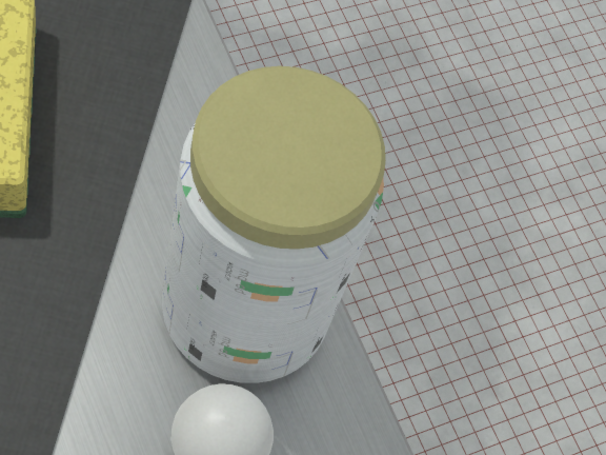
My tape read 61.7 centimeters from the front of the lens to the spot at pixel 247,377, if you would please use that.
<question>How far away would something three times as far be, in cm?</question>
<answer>185.1 centimeters</answer>
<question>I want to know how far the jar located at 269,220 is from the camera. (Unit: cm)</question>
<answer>49.5 centimeters</answer>
